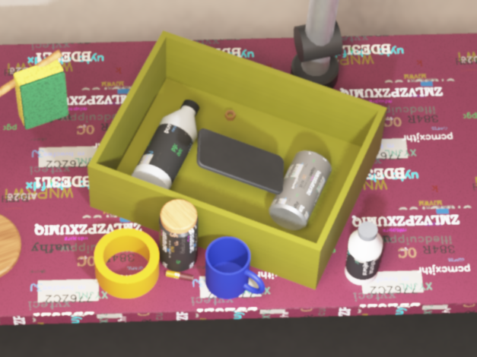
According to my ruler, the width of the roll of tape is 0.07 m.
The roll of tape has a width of 0.07 m.
